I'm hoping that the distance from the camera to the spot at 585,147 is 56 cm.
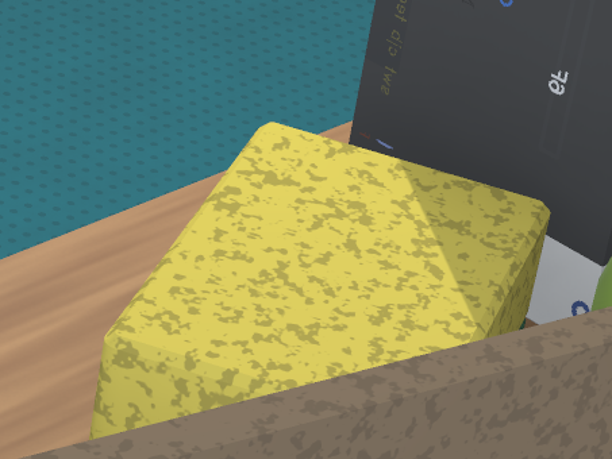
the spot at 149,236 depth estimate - 79 cm
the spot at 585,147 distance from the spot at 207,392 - 12 cm
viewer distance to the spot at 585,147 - 76 cm
